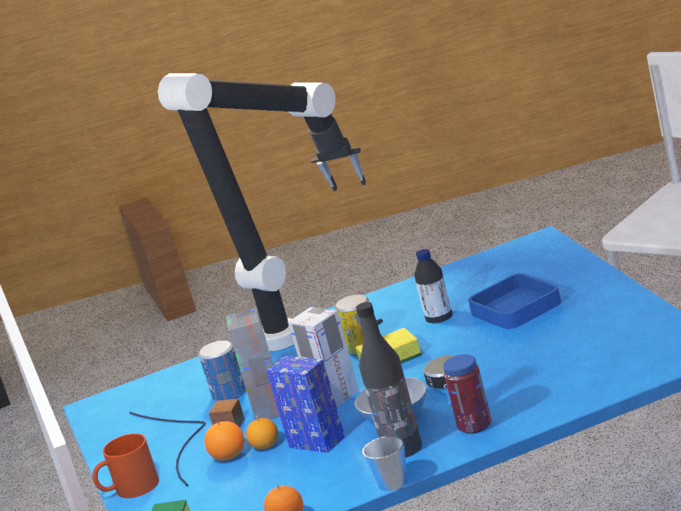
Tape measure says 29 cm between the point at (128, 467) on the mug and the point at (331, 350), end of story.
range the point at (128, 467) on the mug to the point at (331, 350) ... 29 cm
